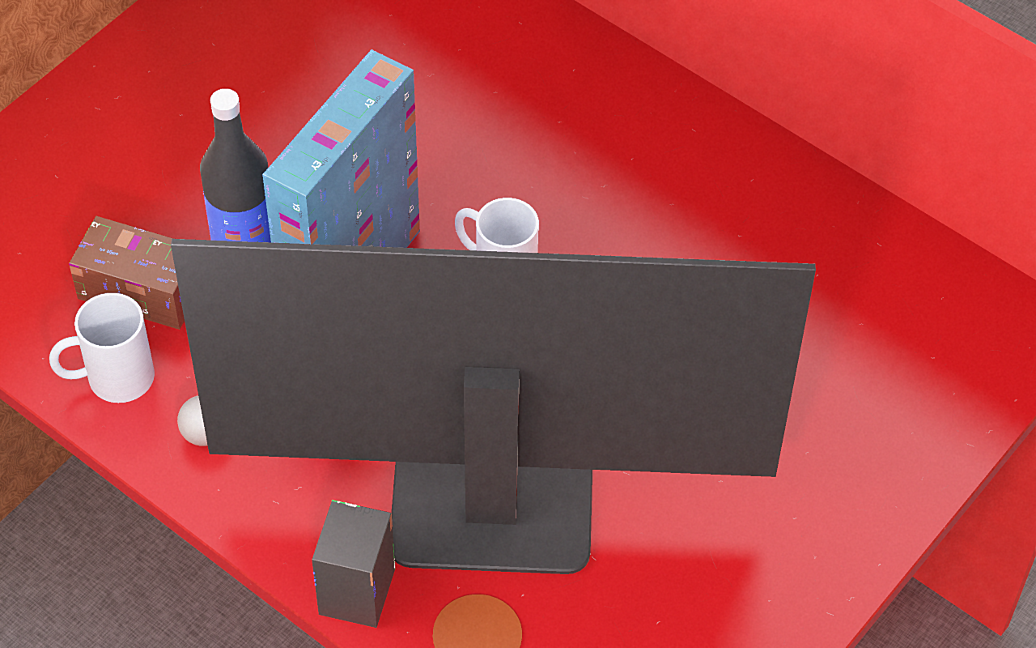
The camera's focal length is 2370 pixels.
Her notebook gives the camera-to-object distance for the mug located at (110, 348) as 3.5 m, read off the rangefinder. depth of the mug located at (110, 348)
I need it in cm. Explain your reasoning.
Distance from the camera = 350.0 cm (your figure)
There's nothing to calculate: the depth is 350.0 cm.
